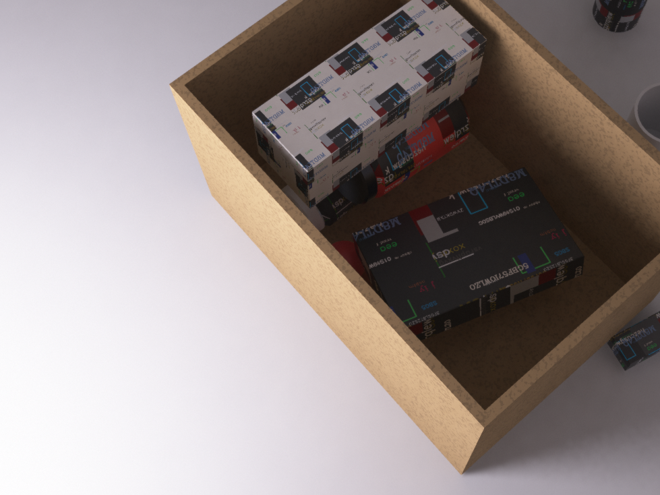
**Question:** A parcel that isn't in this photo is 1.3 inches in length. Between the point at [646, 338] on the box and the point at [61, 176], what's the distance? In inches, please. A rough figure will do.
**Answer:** 24 inches

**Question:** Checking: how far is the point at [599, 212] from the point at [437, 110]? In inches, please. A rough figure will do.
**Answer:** 7 inches

